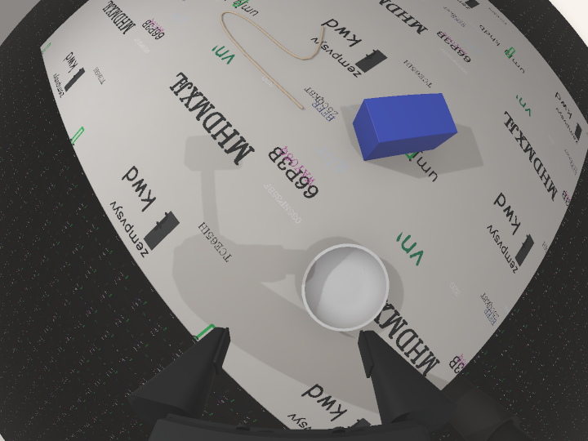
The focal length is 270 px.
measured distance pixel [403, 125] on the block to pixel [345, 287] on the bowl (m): 0.18
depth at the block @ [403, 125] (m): 0.24
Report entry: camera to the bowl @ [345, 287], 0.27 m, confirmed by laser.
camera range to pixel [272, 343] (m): 0.27
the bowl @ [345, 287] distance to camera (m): 0.27
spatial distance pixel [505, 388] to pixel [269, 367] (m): 1.81
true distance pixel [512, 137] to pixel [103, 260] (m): 1.6
